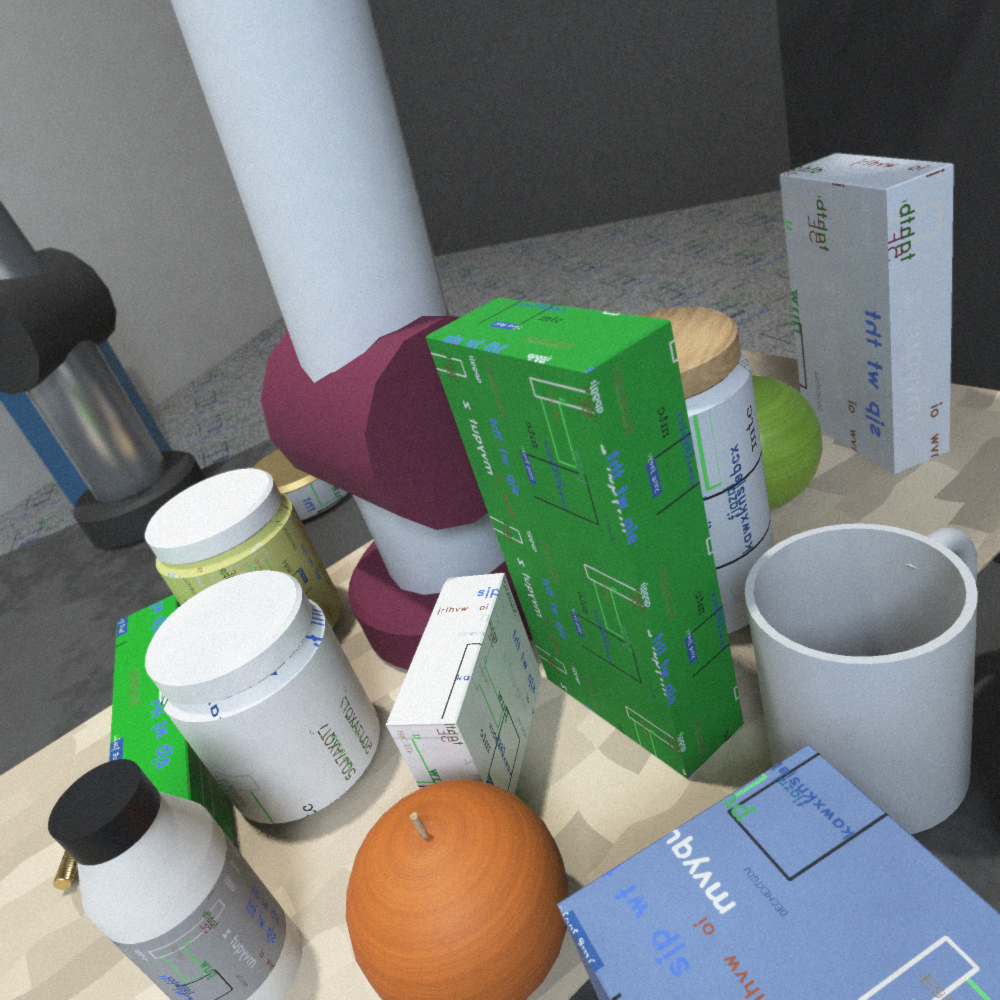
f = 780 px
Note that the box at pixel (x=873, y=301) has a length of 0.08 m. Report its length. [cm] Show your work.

Real size = 8.0 cm, as given
So the length is 8.0 cm.
